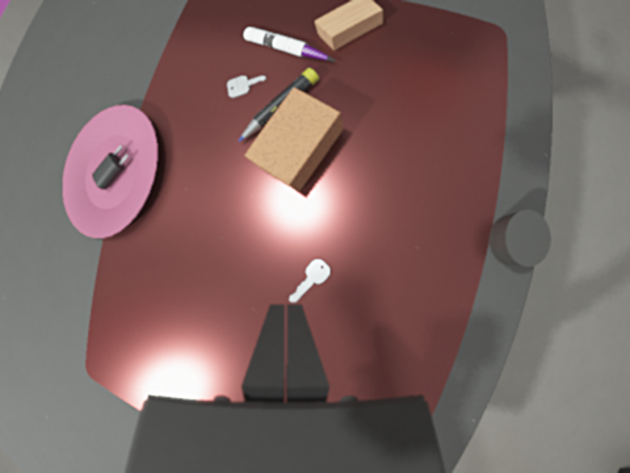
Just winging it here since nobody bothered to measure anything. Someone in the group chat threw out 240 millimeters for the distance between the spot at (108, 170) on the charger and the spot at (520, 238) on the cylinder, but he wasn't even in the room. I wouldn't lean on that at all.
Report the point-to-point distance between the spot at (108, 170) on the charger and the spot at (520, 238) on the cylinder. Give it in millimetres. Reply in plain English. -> They're about 453 millimeters apart.
